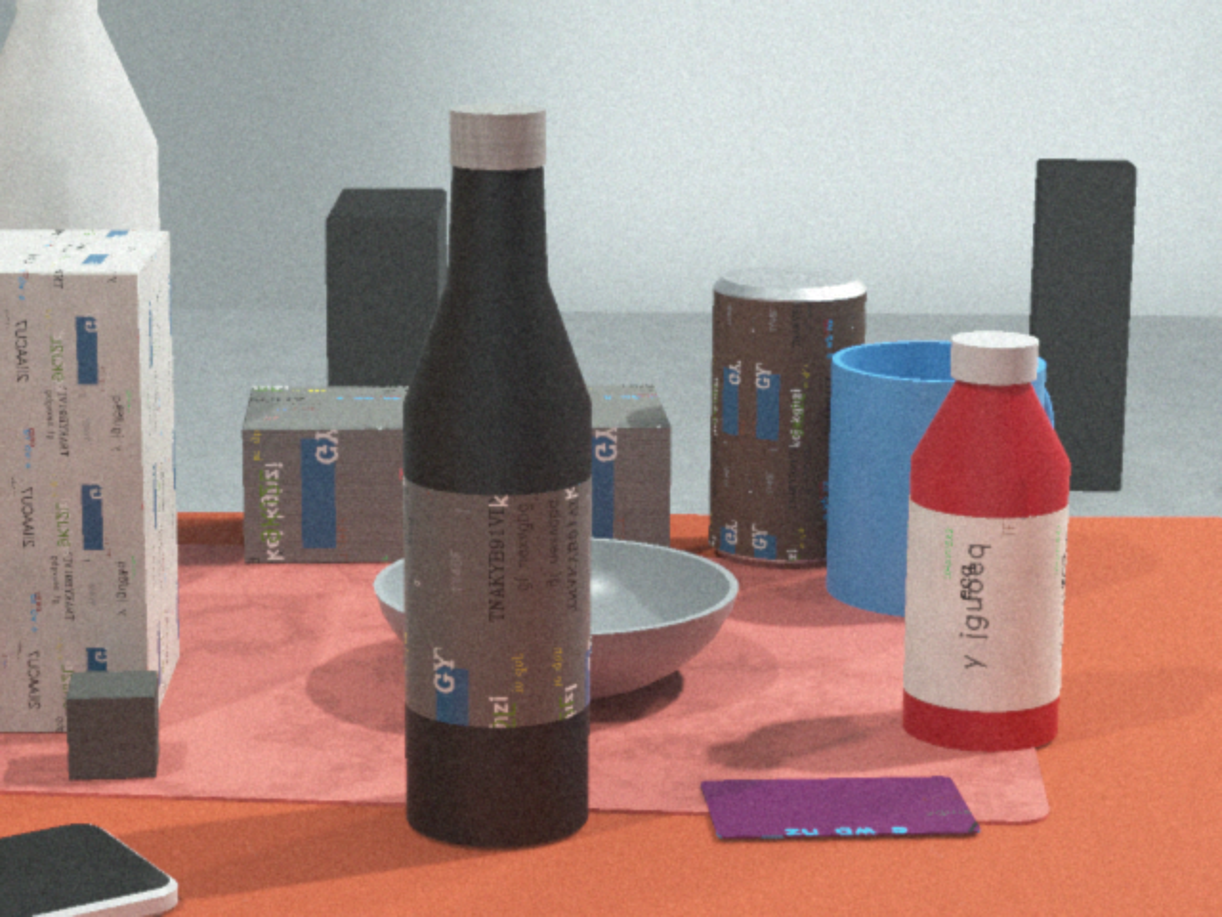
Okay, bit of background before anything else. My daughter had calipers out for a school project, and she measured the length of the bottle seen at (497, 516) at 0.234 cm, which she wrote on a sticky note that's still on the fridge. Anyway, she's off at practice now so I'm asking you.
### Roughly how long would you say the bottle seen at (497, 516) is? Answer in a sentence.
I think there's been a mix-up: it looks like 0.234 metres, not 0.234 cm.

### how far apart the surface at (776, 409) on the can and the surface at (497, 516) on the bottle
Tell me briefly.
About 0.353 metres, straight-line.

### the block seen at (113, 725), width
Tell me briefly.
0.03 metres, roughly.

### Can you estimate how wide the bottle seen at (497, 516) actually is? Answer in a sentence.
It measures about 0.059 metres.

